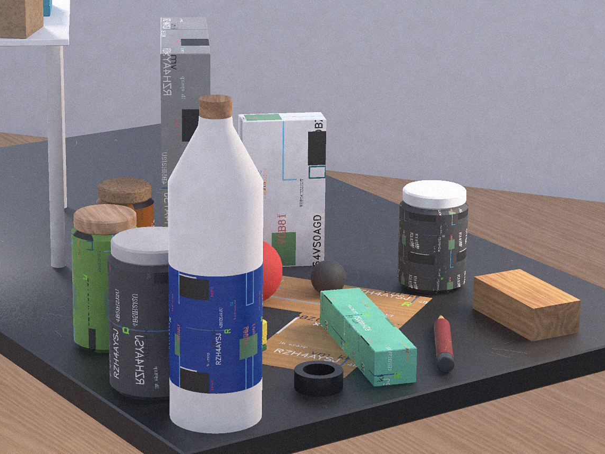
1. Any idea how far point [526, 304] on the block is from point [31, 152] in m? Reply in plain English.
They're about 0.96 m apart.
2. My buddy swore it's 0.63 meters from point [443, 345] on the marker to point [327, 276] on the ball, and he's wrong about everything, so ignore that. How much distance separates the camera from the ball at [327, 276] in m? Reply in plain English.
The ball at [327, 276] sits about 2.17 m away.
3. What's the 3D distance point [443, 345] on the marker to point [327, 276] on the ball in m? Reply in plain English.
It's about 0.22 m.
